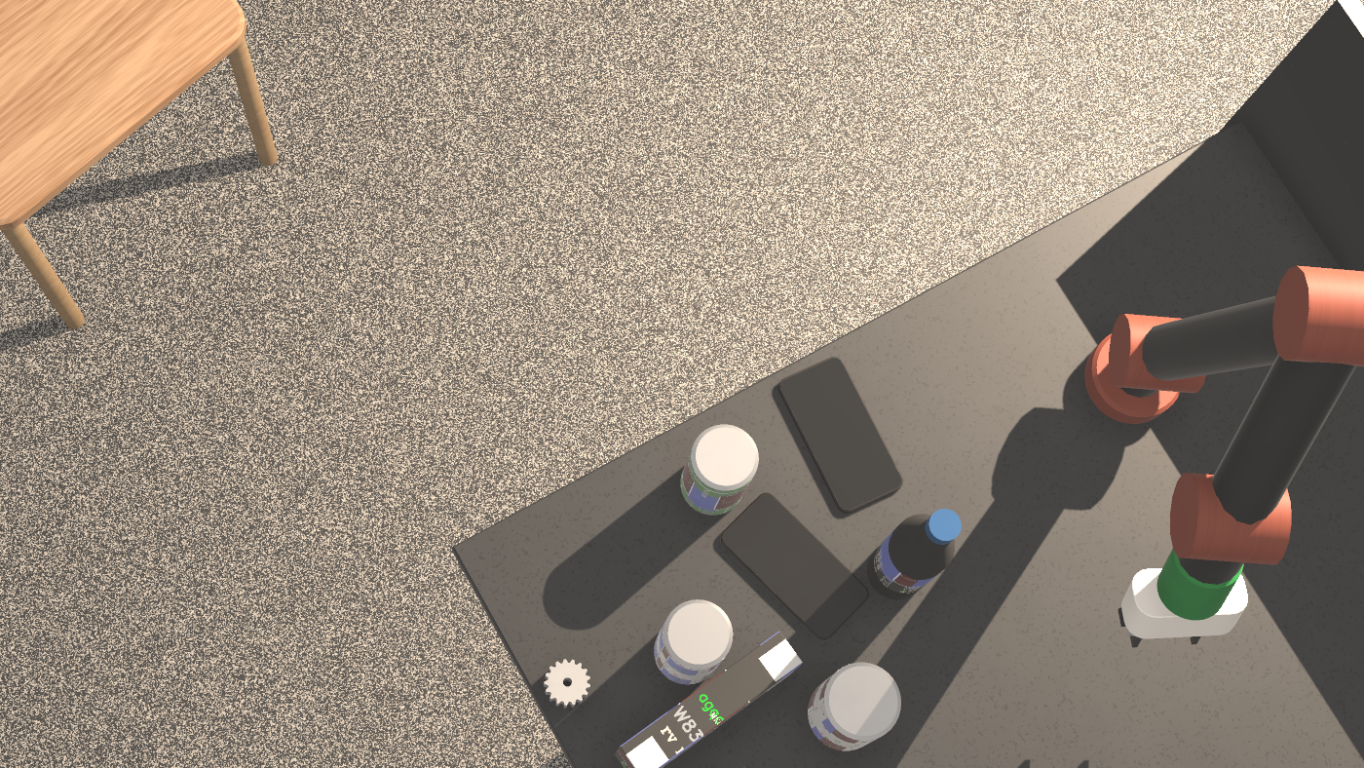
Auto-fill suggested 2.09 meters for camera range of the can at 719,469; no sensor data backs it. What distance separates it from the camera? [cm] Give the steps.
Real span ≈ 6.4 cm
Endpoints: (689, 454), (748, 484)
Span in pixels = sqrt((748 - 689)^2 + (484 - 454)^2) = 66 px
Focal length ≈ 1990 px
Distance from the camera = focal length * real span / span in pixels = 1990 * 6.4 / 66 = 193.0 cm
